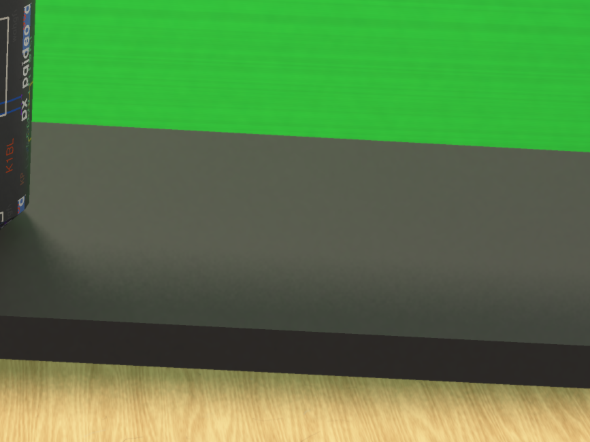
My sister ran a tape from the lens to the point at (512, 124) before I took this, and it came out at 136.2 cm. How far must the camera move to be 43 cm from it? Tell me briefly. It works out to 93.2 cm.
